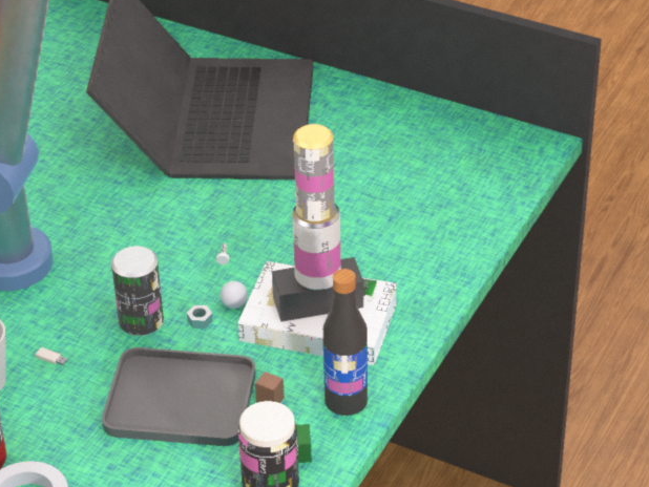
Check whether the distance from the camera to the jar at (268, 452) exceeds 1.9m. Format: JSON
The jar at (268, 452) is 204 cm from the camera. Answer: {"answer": true}
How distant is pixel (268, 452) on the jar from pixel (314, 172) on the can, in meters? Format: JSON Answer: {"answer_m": 0.33}
